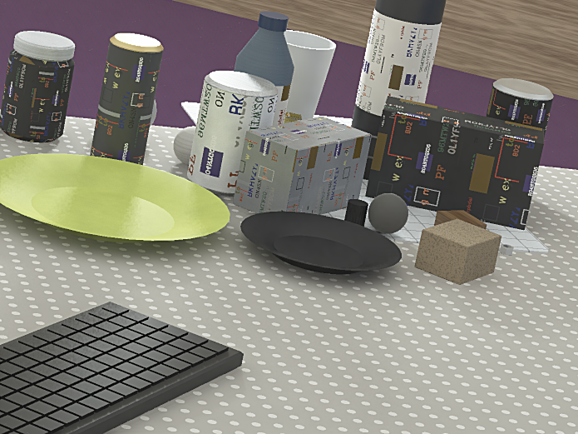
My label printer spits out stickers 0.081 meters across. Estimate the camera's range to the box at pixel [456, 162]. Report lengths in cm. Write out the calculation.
Physical span ≈ 16.8 cm
Edge pixels: (375, 145), (535, 179)
Span in the image = √((535 - 375)² + (179 - 145)²) = 164 px
Focal length ≈ 2200 px
Distance from the camera = focal length × physical span / span in the image = 2200 × 16.8 / 164 = 225.4 cm
